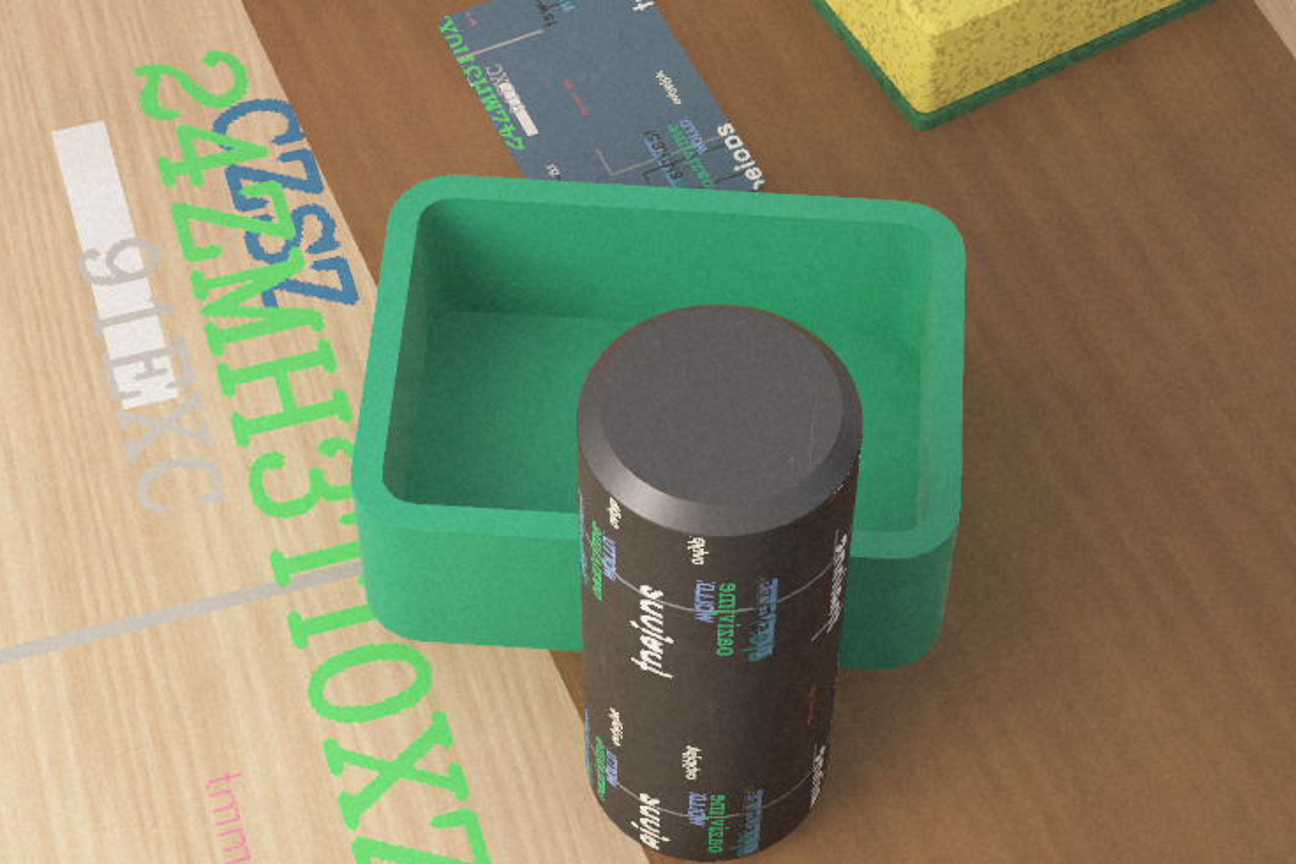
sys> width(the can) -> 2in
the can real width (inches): 2
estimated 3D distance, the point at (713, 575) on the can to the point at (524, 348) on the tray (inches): 7.2
